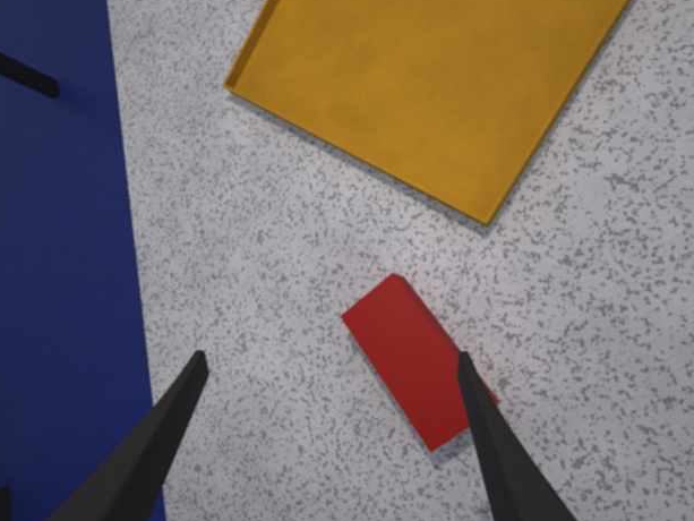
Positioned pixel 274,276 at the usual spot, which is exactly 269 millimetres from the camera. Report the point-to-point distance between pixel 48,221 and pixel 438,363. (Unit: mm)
1795 millimetres
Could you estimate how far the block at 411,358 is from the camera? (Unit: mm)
204 millimetres
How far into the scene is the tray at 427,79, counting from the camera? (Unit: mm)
239 millimetres
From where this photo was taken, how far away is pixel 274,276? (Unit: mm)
269 millimetres
